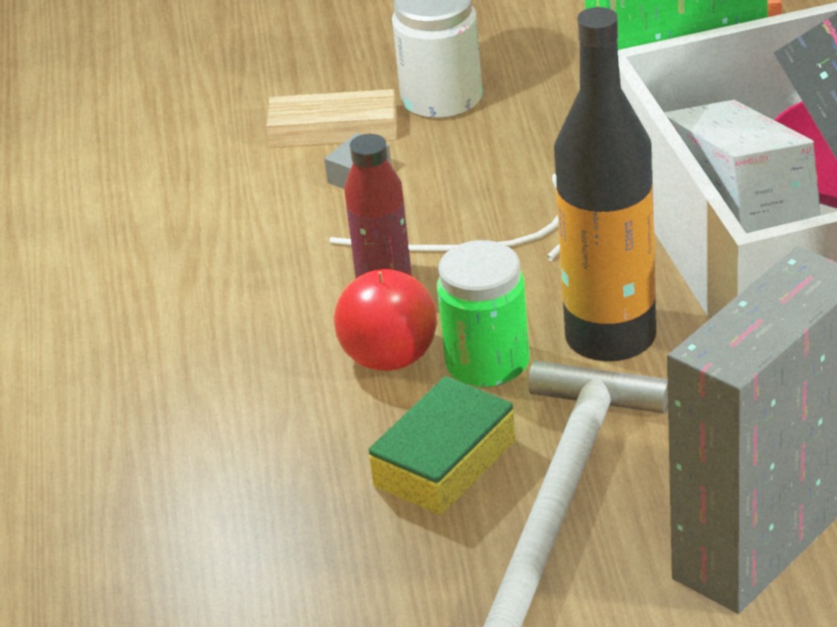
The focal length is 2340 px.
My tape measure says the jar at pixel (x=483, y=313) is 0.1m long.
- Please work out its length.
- 0.1m
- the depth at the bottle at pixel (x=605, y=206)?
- Approximately 1.54m
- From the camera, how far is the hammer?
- Approximately 1.5m
